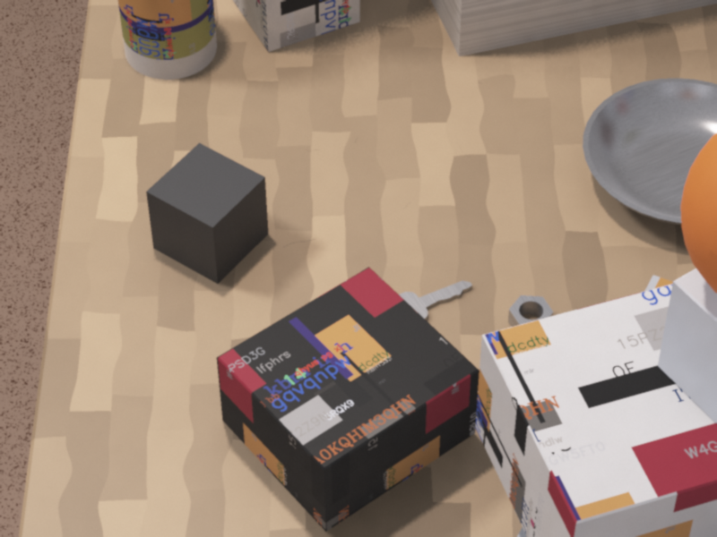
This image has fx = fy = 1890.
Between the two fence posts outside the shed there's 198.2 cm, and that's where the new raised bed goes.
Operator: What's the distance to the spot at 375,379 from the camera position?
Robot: It's roughly 86.4 cm from the lens.
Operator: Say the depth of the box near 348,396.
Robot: The camera is 85.7 cm from the box near 348,396.
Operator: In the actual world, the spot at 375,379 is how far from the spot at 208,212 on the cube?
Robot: 13.9 cm or so.
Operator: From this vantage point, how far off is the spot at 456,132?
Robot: It's 104.2 cm away.
